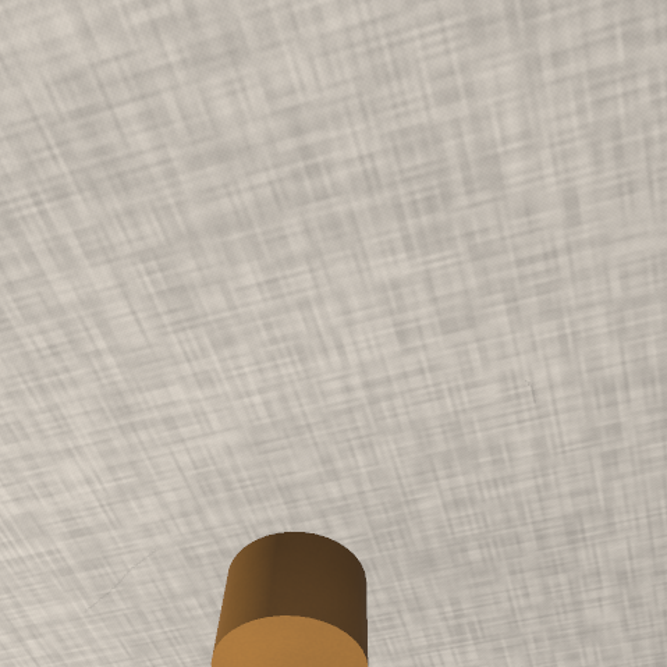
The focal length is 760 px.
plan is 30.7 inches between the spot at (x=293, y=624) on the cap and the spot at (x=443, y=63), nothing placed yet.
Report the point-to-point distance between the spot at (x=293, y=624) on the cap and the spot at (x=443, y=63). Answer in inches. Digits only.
4.5
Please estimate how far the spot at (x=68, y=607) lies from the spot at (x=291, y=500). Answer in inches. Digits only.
2.7
